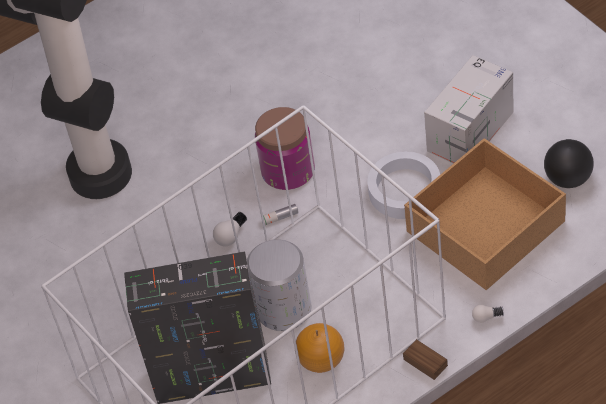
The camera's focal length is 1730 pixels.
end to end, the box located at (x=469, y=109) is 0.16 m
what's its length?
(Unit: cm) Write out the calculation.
Real span: about 16.0 cm (as stated)
There's nothing to calculate: the length is 16.0 cm.
